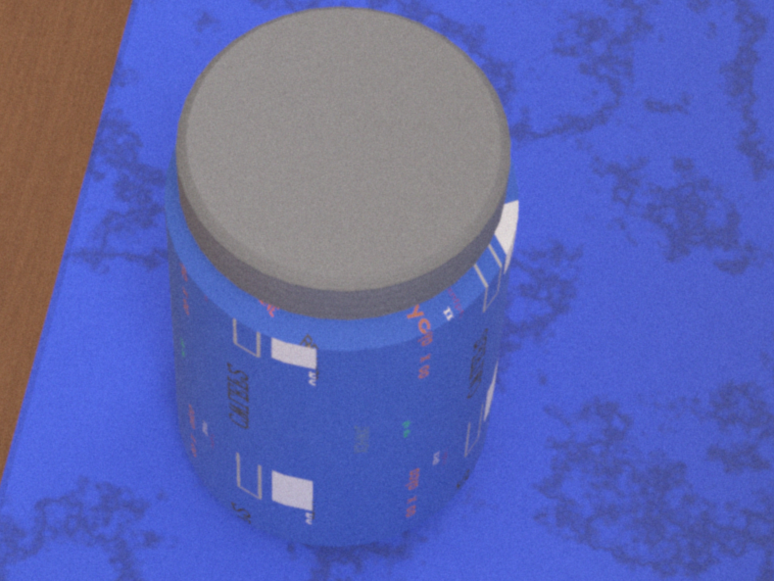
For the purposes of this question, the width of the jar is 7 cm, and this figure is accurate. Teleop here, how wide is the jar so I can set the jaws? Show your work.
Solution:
True size = 7.0 cm (as stated)
Answer: 7.0 cm
